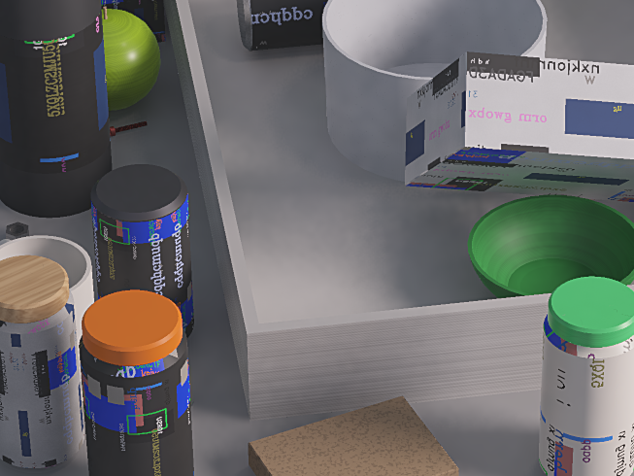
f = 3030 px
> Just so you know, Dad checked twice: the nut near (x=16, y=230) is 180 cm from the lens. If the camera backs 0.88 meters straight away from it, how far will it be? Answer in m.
2.68
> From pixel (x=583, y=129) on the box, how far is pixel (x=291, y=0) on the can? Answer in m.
0.32
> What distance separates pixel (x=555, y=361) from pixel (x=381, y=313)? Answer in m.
0.12
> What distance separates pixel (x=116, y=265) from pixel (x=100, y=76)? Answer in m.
0.16
